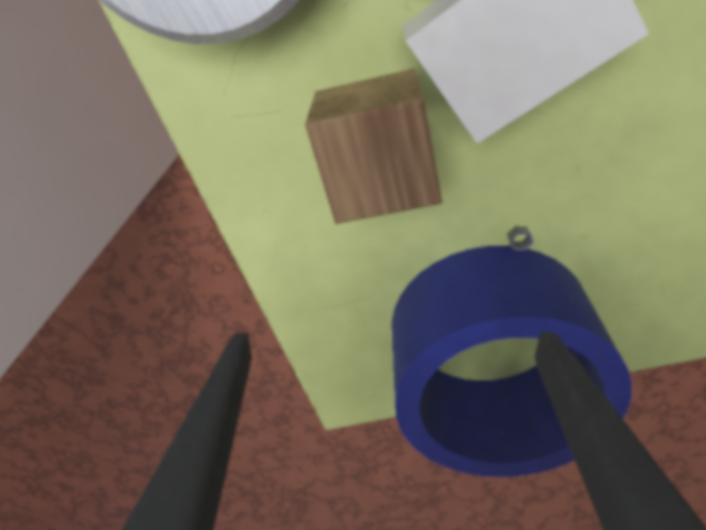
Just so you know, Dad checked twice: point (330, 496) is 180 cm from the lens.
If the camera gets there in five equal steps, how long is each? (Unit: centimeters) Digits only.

36

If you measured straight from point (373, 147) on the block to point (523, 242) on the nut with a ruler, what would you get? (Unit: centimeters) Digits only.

12

